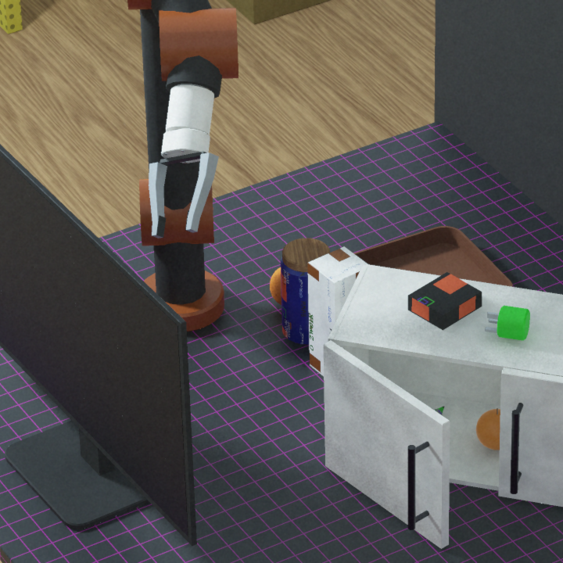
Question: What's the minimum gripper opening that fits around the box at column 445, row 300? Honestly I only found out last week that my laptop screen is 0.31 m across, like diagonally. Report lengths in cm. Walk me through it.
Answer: Depth ≈ 461.1 cm
Opposite edges: (419, 316), (470, 285)
Size in pixels = √((470 - 419)² + (316 - 285)²) = 60 px
Focal length ≈ 3250 px
True size = depth × size in pixels / focal length = 461.1 × 60 / 3250 = 8.5 cm
